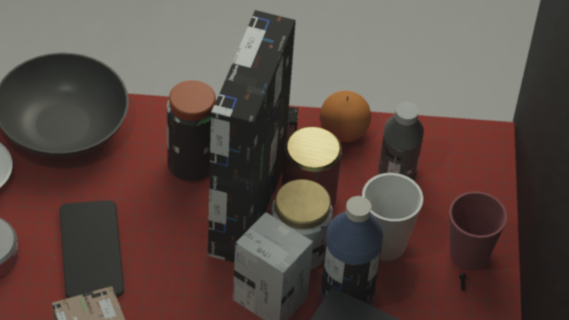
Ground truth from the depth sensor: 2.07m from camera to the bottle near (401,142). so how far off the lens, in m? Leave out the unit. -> 2.07
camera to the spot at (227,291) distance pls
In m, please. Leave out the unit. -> 2.02
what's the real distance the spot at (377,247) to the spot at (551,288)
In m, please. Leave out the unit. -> 0.21
